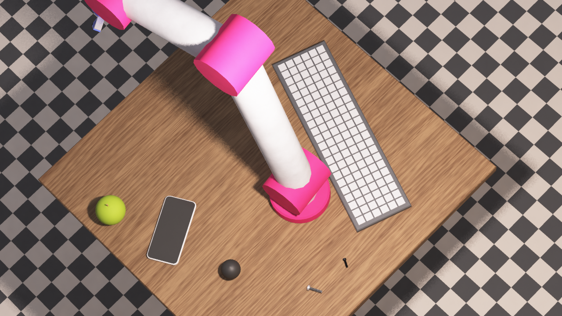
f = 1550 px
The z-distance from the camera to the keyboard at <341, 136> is 11.1 ft.
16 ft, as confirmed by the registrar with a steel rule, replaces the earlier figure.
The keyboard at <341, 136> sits 16 ft from the camera.
